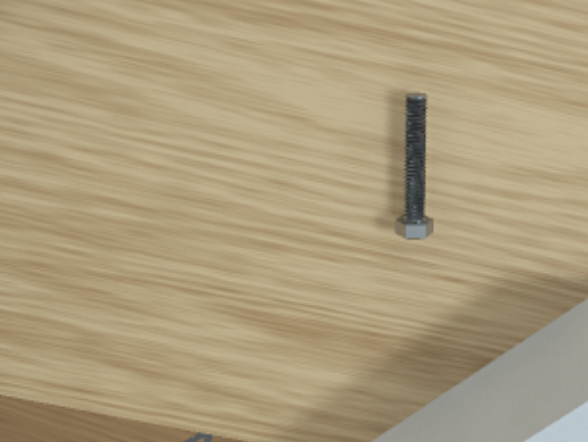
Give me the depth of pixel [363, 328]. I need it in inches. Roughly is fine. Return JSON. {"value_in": 10}
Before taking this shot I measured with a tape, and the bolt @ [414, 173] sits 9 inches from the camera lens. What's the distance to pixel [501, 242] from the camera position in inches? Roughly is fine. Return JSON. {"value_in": 9}
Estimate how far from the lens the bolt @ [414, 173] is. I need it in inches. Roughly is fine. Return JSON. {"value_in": 9}
